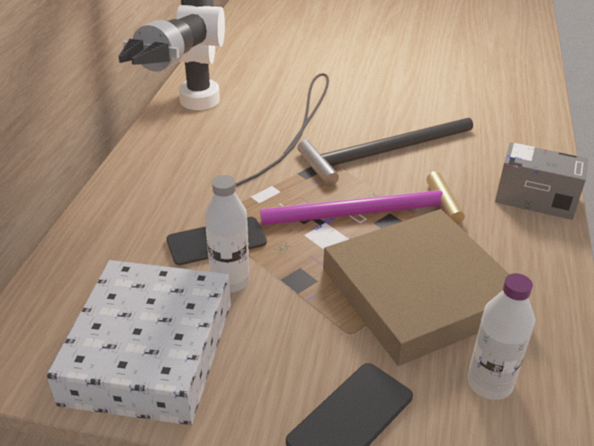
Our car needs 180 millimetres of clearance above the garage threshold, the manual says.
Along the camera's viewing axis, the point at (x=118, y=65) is 1382 millimetres out.
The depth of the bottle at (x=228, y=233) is 922 millimetres.
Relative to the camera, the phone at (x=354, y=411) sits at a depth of 827 millimetres.
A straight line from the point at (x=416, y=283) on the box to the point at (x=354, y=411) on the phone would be 204 millimetres long.
